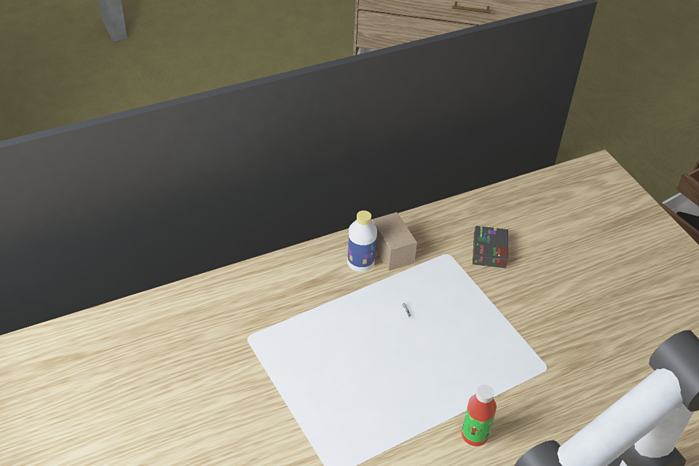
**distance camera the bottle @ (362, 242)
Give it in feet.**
6.4

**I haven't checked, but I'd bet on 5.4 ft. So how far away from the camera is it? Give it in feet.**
6.4

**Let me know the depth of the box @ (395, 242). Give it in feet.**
6.5

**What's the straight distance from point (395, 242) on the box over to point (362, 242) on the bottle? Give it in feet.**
0.3

